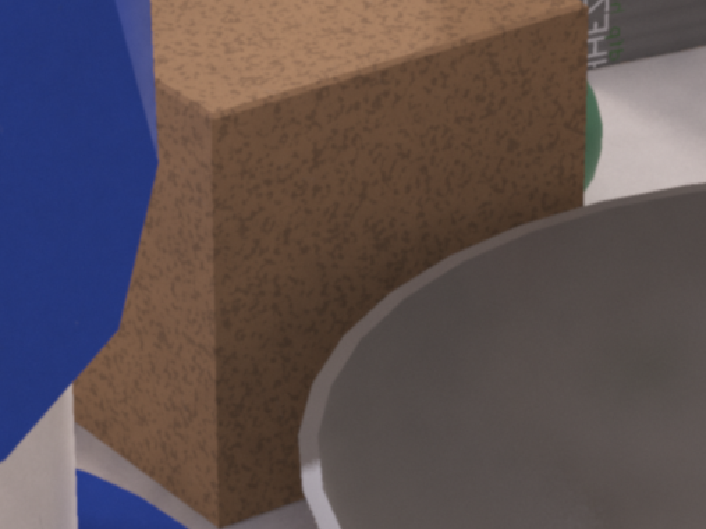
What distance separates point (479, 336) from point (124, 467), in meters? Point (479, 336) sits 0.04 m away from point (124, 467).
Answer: 0.04
